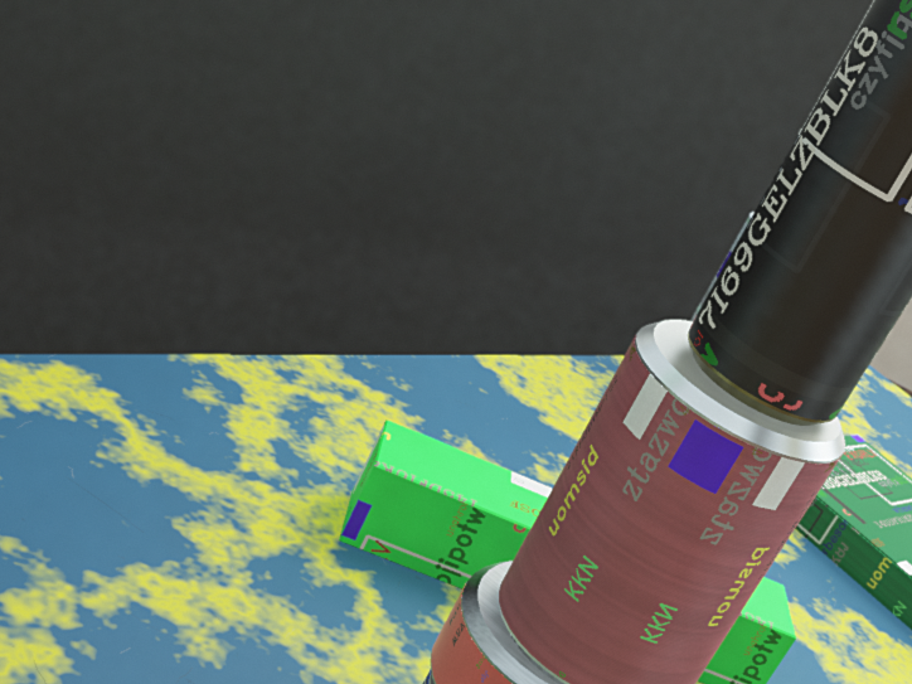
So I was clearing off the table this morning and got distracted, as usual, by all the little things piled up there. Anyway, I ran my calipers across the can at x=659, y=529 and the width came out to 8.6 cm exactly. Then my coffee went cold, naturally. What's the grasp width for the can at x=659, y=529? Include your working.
Real size = 8.6 cm (from the question)
So the width is 8.6 cm.
